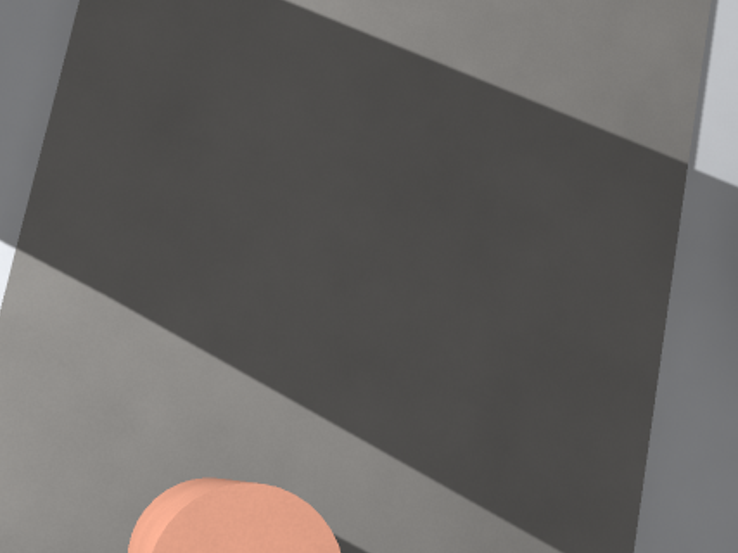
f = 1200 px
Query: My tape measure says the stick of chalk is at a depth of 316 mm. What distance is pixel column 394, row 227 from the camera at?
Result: 386 mm
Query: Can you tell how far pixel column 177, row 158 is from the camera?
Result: 371 mm
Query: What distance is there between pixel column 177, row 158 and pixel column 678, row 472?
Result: 193 mm
